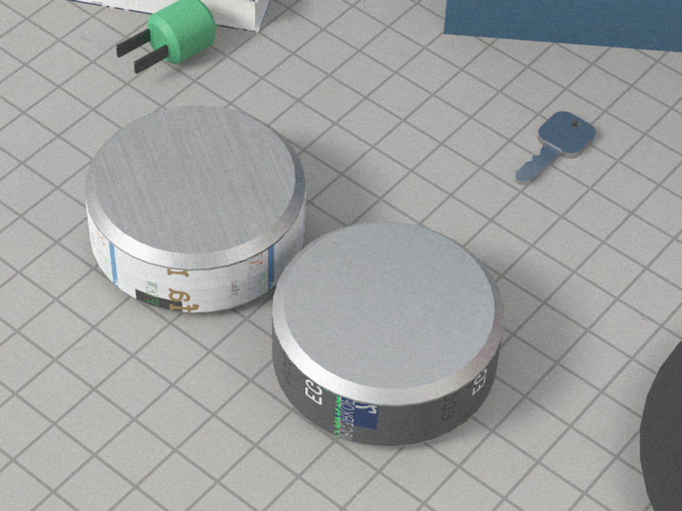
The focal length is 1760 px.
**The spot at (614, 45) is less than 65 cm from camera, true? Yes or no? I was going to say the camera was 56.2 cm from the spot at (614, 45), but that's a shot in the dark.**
no

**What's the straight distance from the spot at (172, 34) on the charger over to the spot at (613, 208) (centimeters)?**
20 cm

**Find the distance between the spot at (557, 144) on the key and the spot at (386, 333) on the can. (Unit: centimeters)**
15 cm

